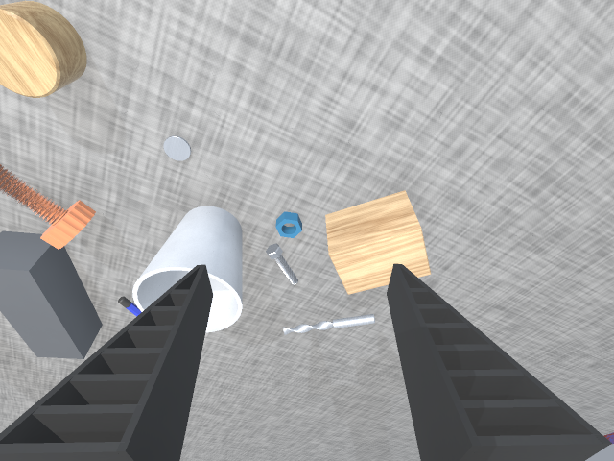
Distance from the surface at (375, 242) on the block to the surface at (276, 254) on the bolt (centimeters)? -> 9.5
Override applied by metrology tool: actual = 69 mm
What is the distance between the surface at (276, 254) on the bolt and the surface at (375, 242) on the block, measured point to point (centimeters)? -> 6.9
